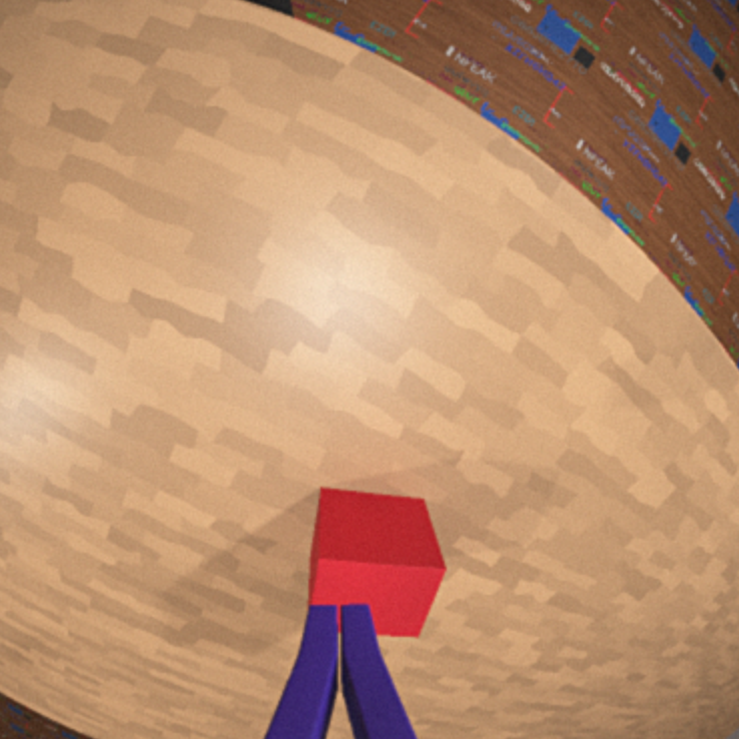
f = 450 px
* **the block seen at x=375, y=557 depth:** 0.17 m
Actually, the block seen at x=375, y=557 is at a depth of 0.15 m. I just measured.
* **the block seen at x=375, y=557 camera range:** 0.15 m
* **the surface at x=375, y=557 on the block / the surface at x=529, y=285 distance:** 0.12 m
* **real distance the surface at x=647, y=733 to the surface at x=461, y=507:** 0.48 m
